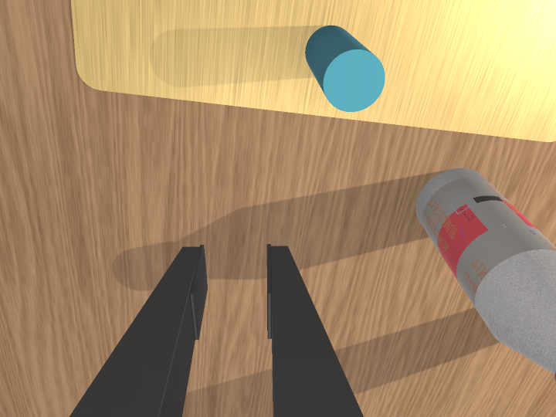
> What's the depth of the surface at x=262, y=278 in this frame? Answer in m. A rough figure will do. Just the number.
0.36
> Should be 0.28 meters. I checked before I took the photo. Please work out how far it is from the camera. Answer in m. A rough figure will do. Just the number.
0.28
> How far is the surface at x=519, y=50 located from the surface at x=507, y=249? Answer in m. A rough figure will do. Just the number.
0.1
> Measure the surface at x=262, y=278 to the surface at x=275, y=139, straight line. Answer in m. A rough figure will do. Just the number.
0.09
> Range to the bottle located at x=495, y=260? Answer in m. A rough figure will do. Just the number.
0.19
